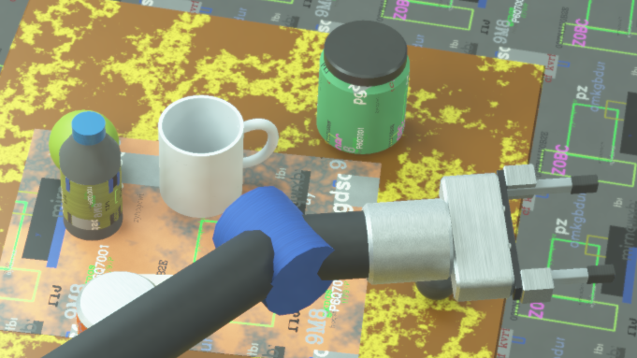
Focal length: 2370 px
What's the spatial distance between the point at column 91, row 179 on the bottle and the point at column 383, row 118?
~0.29 metres
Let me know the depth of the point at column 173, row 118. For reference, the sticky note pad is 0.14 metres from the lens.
~2.2 metres
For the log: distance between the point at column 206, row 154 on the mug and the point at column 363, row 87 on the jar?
~0.17 metres
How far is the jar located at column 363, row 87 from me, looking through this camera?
~2.21 metres
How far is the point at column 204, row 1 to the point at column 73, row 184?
~1.6 metres
